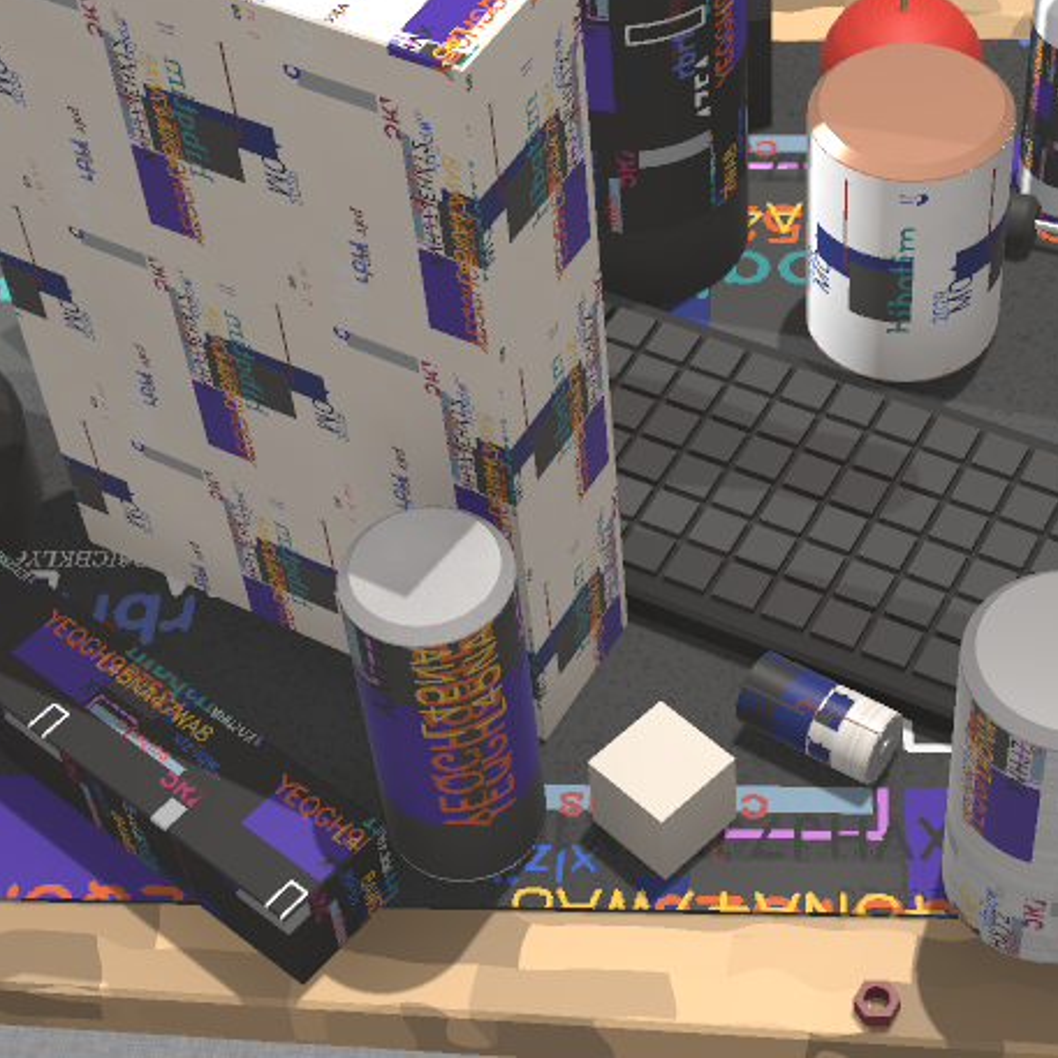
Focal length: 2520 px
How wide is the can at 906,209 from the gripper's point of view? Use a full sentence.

The physical width of the can at 906,209 comes out to 7.2 centimetres.

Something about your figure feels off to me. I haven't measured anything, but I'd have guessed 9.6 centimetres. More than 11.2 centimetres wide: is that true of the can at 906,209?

No.

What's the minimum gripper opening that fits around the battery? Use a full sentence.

Measured across, the battery comes to 2.5 centimetres.

